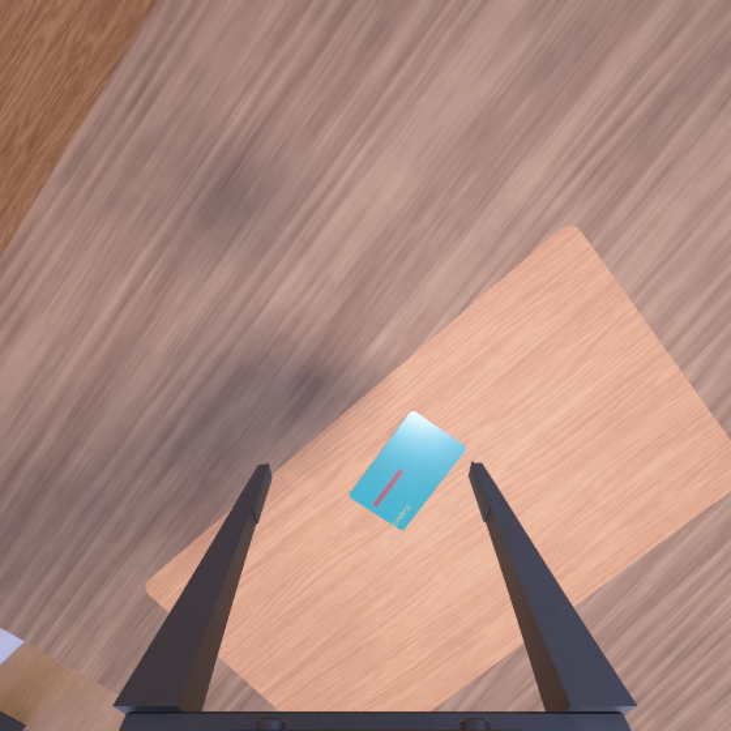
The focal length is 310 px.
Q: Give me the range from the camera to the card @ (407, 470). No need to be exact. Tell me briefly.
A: About 10 inches.
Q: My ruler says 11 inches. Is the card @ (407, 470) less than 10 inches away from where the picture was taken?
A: Nope
